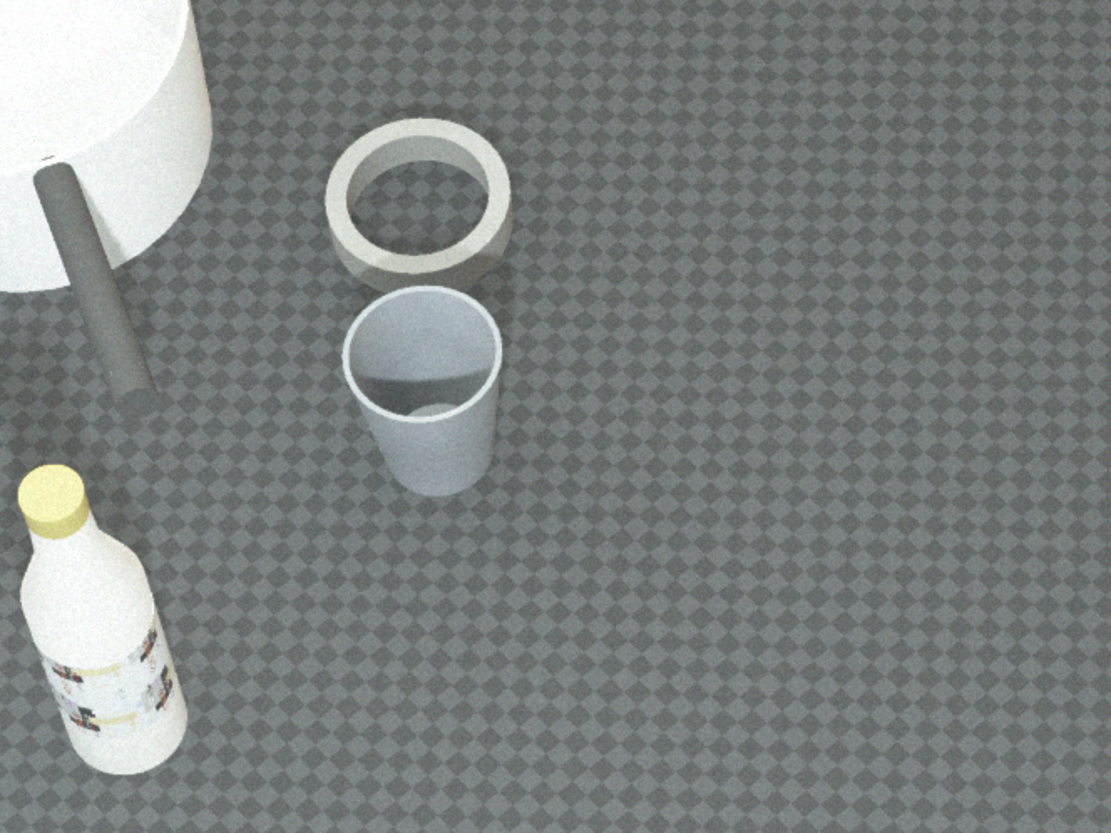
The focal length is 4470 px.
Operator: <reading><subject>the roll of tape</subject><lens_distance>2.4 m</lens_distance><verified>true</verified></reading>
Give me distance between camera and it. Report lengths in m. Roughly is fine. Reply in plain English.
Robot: It's 2.4 m away.
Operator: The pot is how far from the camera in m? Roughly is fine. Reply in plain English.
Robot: The camera is 2.4 m from the pot.
